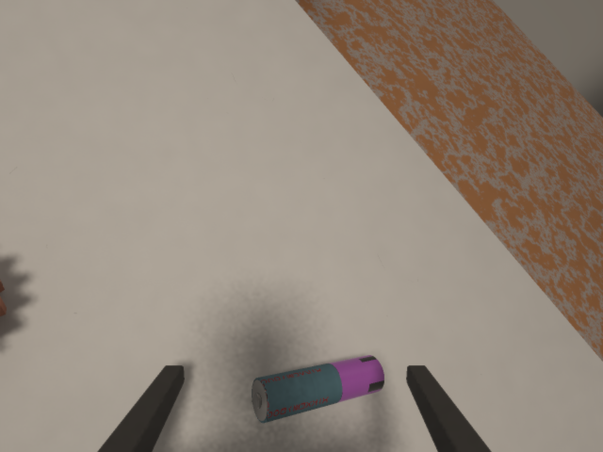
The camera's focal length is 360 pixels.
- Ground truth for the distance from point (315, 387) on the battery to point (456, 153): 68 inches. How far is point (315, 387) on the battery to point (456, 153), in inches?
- 68 inches
